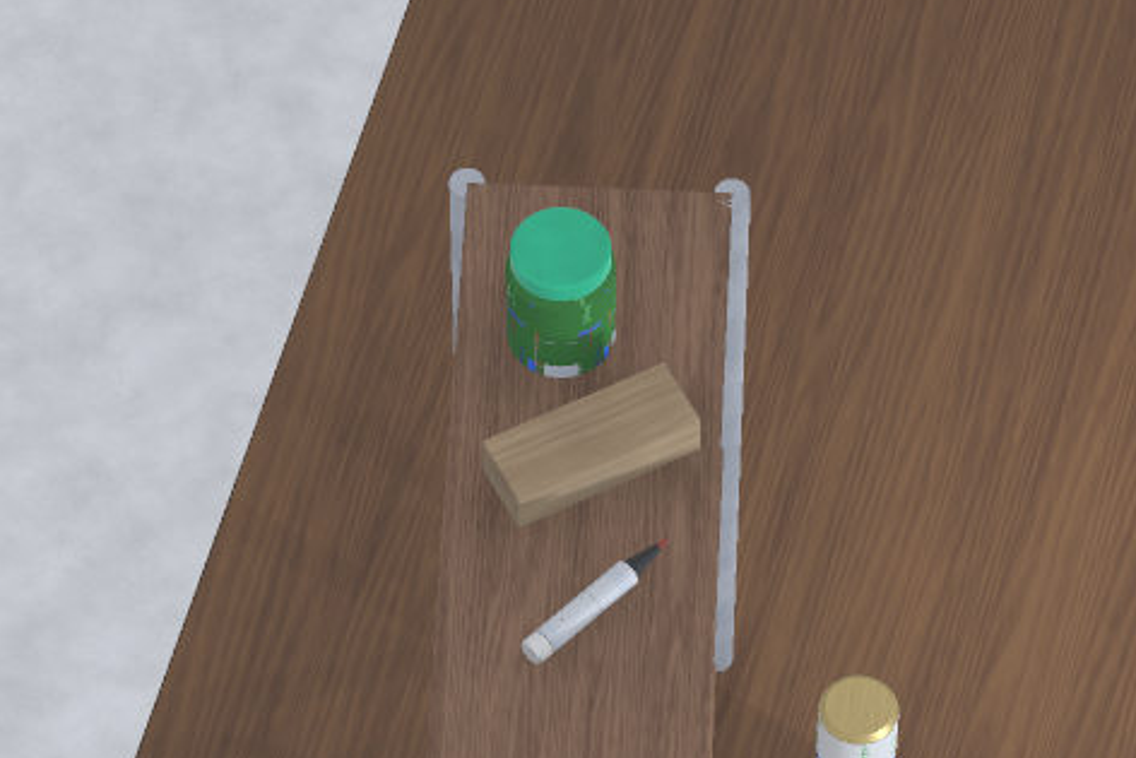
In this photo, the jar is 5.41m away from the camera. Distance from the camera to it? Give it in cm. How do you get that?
Distance from the camera = 541.0 cm, as given
Answer: 541.0 cm
